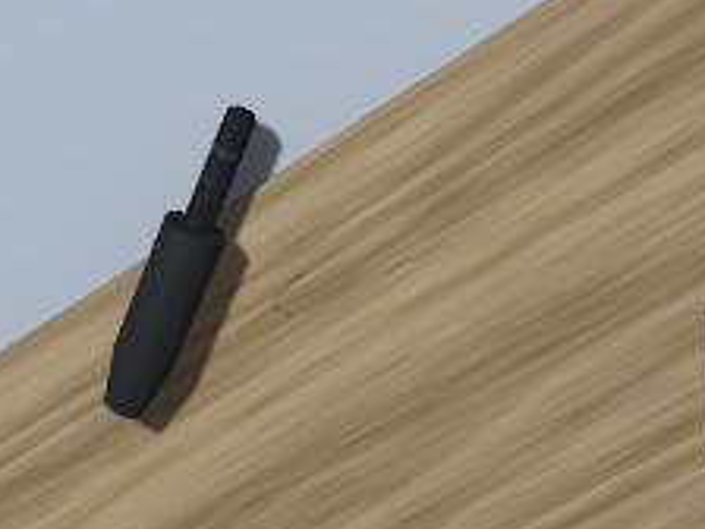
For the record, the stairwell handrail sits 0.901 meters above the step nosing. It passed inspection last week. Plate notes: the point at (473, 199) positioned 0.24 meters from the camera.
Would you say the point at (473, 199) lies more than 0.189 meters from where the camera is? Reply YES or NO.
YES

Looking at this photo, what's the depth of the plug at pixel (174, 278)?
Depth: 0.234 meters.

